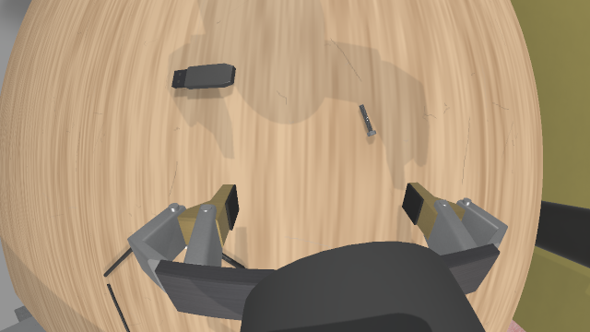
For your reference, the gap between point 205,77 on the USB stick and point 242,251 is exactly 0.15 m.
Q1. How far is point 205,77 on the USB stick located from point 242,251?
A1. 0.15 m

